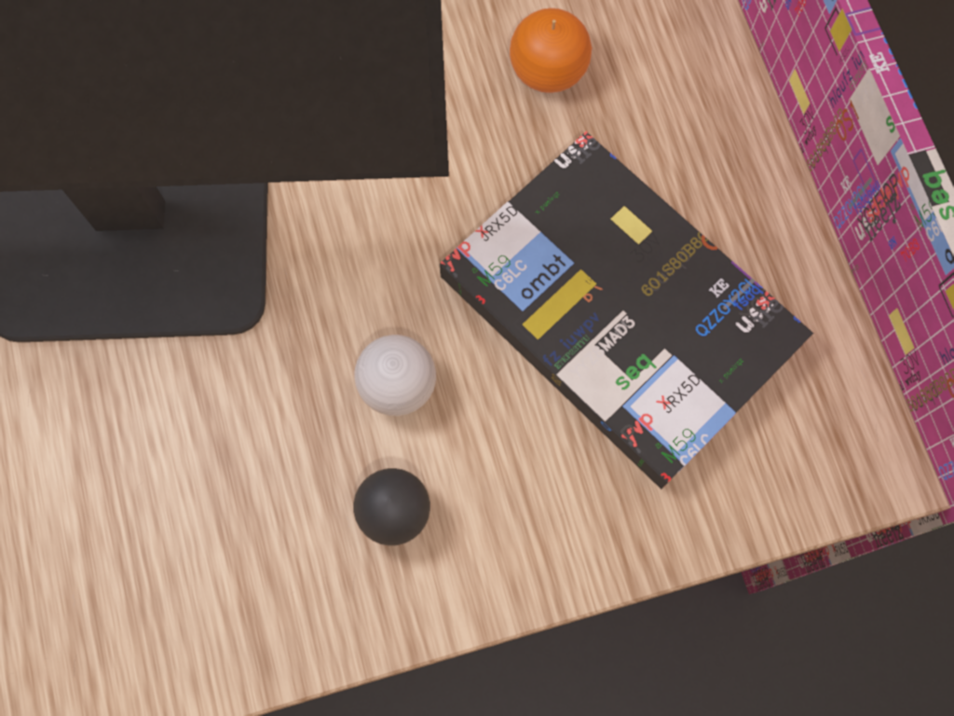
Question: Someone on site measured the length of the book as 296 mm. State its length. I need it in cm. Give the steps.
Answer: Physical span = 29.6 cm (from the question)
So the length is 29.6 cm.
